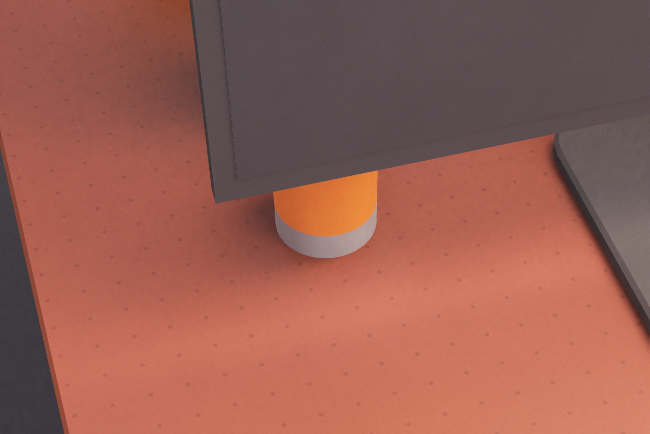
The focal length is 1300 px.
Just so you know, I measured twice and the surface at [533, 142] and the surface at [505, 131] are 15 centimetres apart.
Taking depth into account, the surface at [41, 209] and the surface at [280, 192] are 13 centimetres apart.
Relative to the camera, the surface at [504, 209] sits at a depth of 66 centimetres.
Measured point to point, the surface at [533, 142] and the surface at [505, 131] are 15 centimetres apart.
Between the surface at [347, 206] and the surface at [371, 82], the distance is 12 centimetres.
